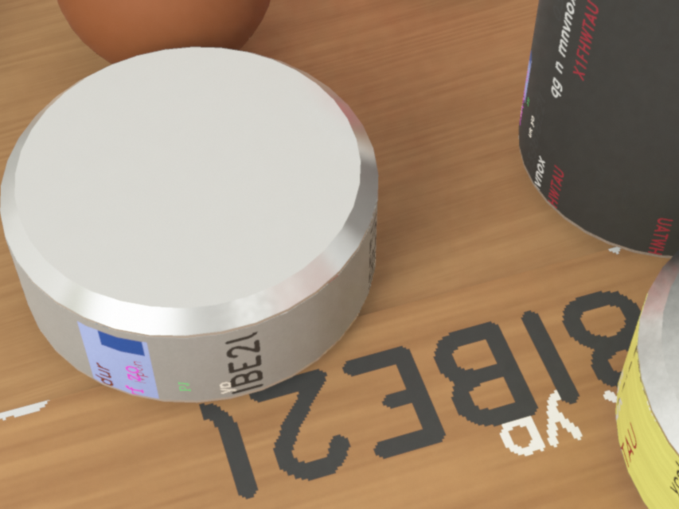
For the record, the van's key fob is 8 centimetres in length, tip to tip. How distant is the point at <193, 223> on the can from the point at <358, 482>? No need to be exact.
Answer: Around 7 centimetres.
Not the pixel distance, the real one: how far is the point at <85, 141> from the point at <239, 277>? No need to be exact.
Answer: Around 5 centimetres.
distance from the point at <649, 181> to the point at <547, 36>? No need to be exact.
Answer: Around 4 centimetres.
